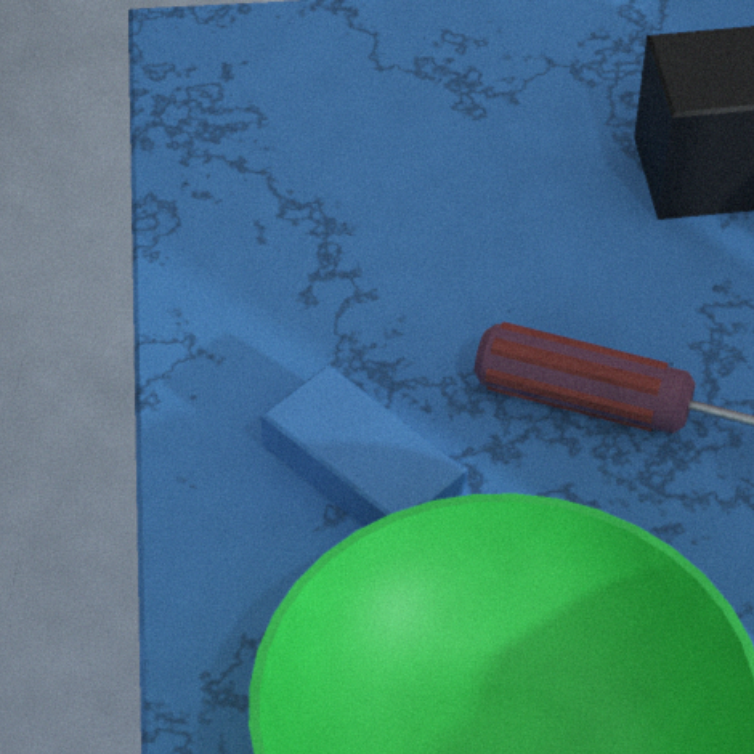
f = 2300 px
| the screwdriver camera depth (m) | 0.744 |
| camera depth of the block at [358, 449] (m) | 0.728 |
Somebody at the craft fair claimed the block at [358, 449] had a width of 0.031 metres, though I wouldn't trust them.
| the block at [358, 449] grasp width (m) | 0.034 |
